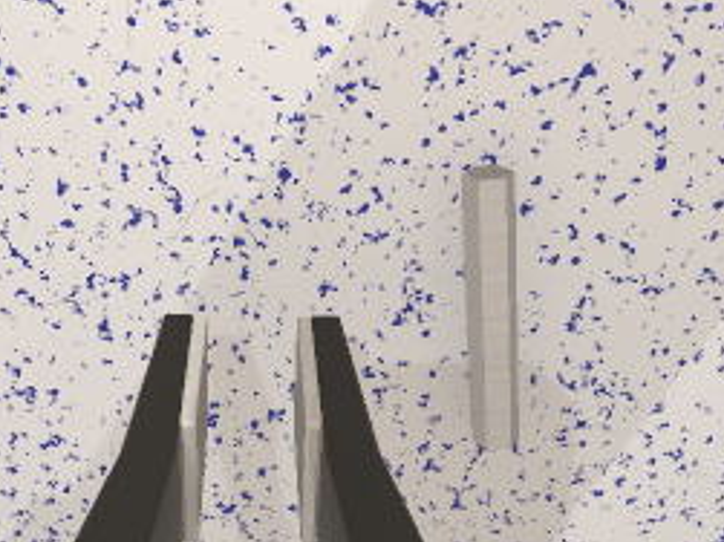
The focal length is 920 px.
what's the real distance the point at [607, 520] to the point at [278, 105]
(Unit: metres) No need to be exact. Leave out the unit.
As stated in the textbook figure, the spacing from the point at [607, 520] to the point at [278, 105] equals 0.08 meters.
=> 0.08
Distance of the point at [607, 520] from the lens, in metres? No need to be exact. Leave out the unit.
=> 0.14
